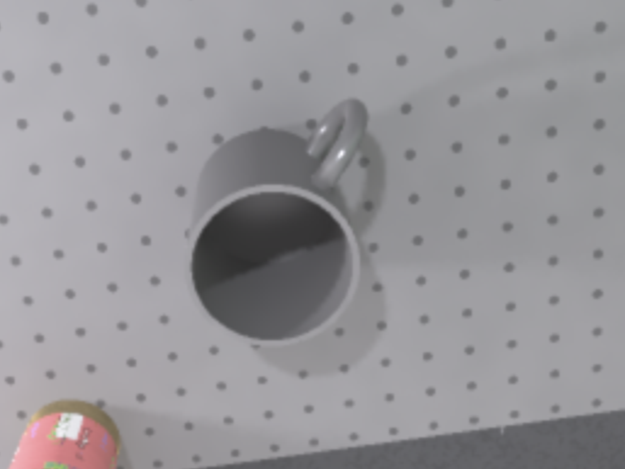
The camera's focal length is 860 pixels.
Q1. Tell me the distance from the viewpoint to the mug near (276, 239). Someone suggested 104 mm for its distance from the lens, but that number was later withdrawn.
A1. The depth is 462 mm.

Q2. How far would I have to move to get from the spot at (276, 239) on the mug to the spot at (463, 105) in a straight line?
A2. Straight line: 118 mm.

